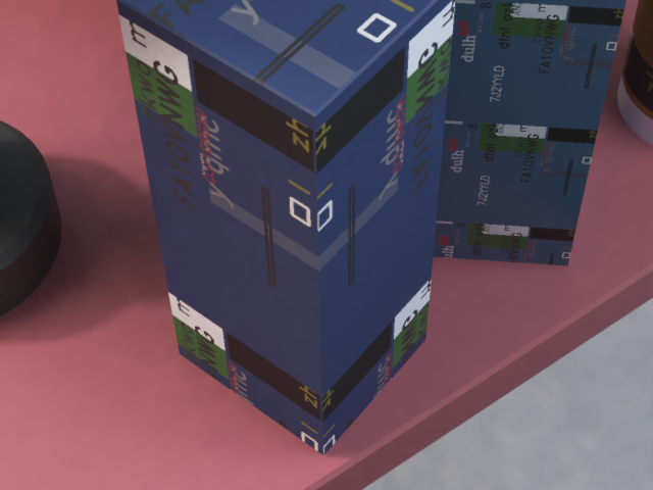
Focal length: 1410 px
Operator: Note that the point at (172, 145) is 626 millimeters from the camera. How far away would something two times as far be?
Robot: Going by the figure you gave, it's 1252 millimeters.
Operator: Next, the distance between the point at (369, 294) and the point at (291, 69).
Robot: It comes to 168 millimeters.
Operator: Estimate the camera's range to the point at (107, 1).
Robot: The camera is 961 millimeters from the point at (107, 1).
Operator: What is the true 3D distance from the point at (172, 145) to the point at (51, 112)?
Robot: I get 299 millimeters.
